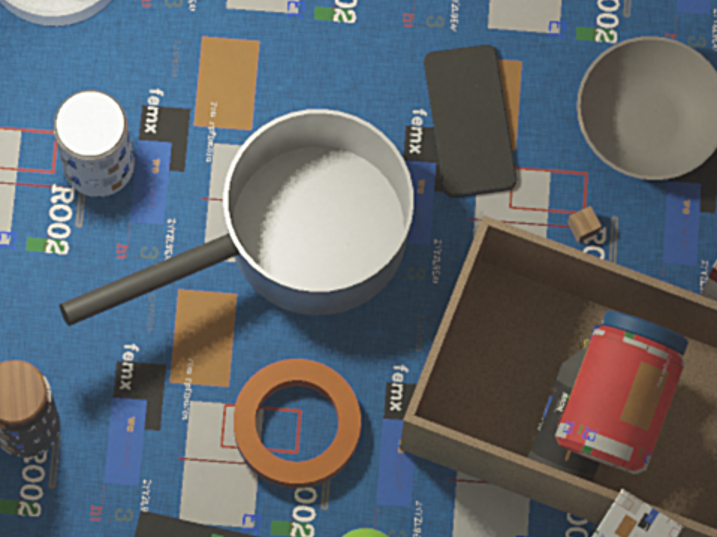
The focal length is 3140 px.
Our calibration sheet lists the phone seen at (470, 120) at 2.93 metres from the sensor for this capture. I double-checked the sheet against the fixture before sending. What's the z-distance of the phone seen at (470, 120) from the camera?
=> No need to estimate: it's 2.93 metres.
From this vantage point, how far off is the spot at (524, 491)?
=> It's 2.82 metres away.
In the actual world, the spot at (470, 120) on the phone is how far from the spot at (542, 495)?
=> I get 0.37 metres.
